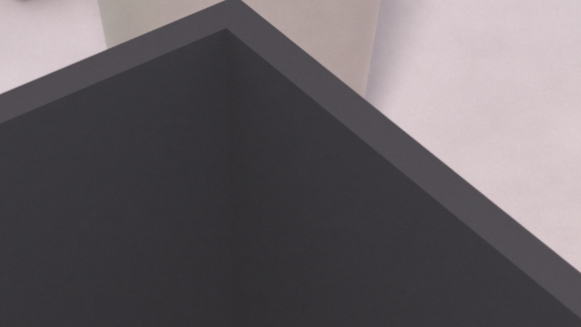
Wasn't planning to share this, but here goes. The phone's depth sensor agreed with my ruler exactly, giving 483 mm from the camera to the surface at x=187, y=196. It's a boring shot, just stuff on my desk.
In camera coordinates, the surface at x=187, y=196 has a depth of 483 mm.
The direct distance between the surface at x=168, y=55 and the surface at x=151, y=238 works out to 39 mm.
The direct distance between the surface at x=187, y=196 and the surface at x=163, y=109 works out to 22 mm.
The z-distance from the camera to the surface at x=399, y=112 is 725 mm.
